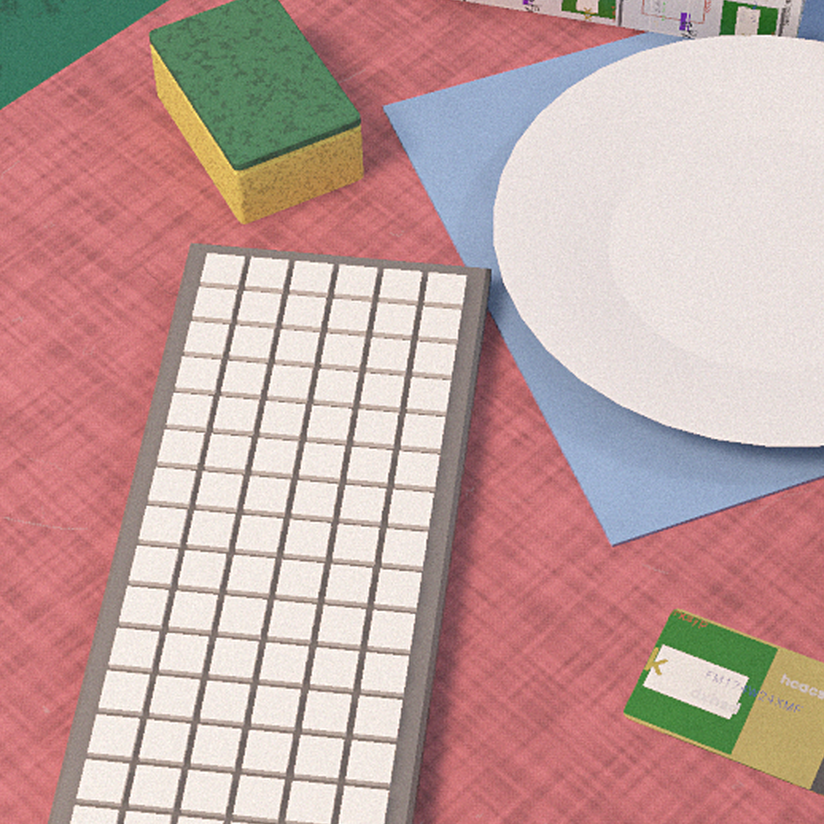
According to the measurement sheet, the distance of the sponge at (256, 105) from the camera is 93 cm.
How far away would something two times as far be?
186 cm
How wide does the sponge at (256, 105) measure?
6 cm
